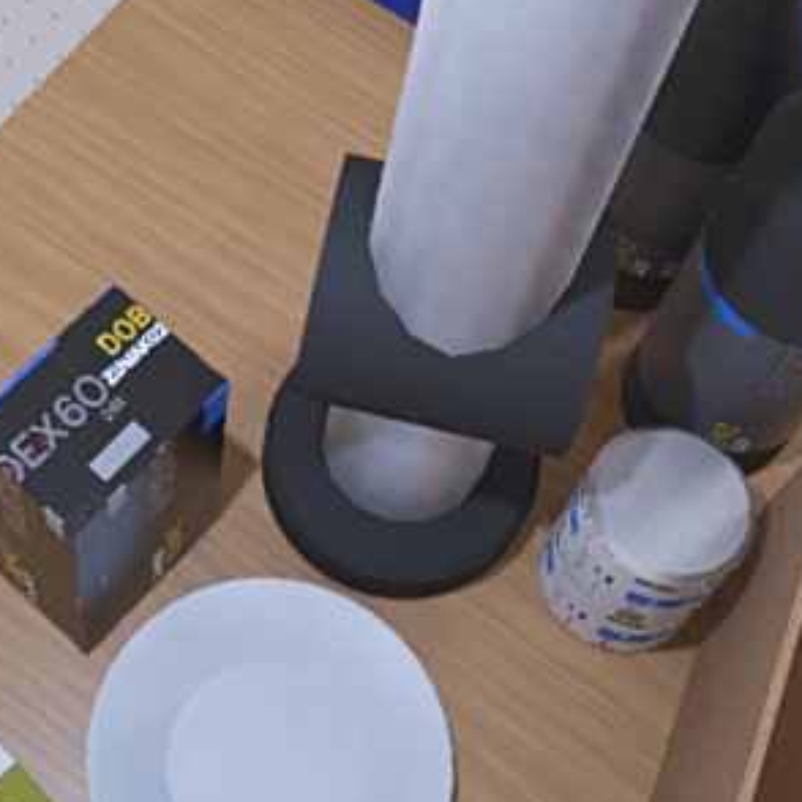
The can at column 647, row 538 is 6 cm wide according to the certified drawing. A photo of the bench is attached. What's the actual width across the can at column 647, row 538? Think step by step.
Physical size ≈ 6.0 cm (as stated)
Answer: 6.0 cm
